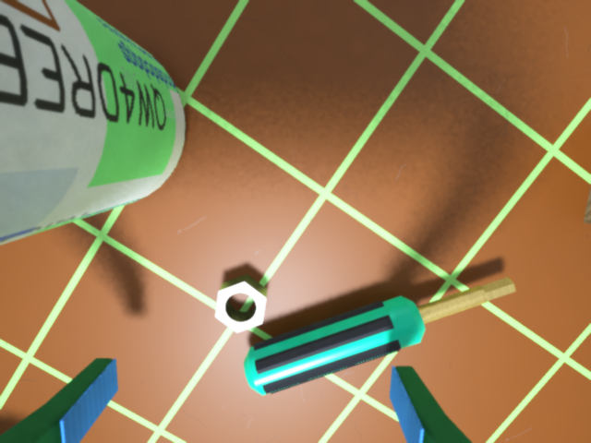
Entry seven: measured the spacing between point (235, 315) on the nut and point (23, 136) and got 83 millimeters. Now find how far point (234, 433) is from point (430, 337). 74 millimeters
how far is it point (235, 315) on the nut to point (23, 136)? 83 millimeters
